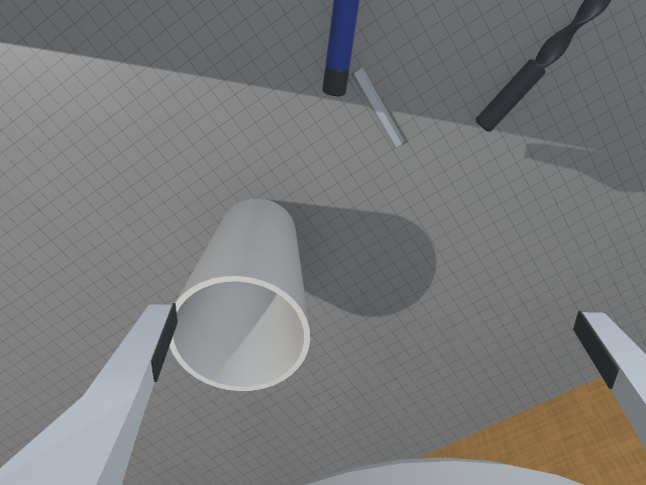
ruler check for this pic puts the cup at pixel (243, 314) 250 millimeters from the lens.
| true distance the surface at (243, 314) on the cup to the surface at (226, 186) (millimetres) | 59 |
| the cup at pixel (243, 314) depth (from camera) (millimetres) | 250 |
